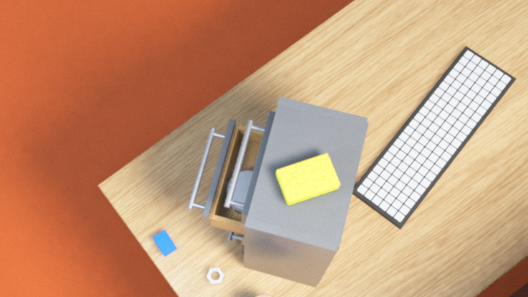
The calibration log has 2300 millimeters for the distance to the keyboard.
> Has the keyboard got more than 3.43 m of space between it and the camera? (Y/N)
N
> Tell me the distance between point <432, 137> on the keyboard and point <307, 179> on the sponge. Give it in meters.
0.71 m
